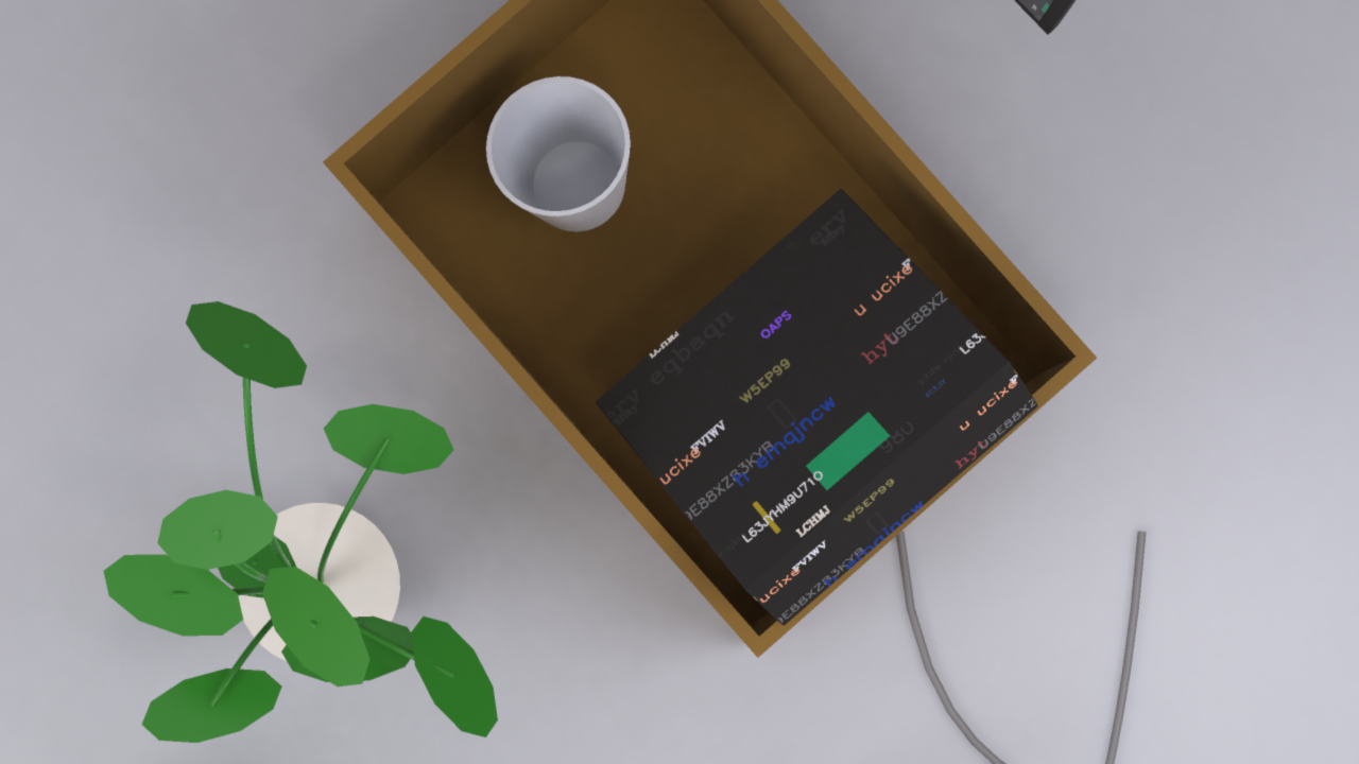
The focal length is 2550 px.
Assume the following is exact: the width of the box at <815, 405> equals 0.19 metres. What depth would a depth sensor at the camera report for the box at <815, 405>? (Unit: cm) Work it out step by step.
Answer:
Real size = 19.0 cm (your figure)
Opposite edges: (686, 516), (943, 294)
Size in the image = √((943 − 686)² + (516 − 294)²) = 340 px
Distance from the camera = focal length × real size / size in the image = 2550 × 19.0 / 340 = 142.5 cm
